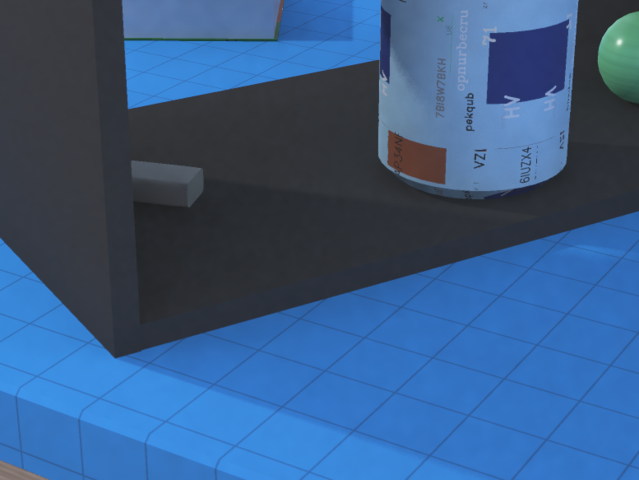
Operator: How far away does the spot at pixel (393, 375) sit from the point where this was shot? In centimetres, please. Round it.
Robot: 46cm
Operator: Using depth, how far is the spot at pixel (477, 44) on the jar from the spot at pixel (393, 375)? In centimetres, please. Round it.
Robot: 13cm
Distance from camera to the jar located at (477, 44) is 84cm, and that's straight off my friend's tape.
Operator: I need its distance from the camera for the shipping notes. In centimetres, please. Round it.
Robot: 84cm
